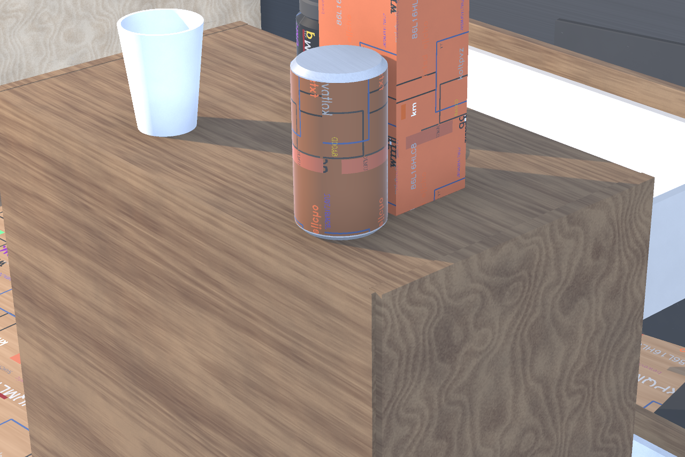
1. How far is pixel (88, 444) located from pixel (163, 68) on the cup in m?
Around 0.383m.
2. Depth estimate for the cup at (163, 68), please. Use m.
Around 1.206m.
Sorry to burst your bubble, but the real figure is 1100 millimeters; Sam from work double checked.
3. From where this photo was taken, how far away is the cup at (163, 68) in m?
1.1m.
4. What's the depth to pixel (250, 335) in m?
Around 1.024m.
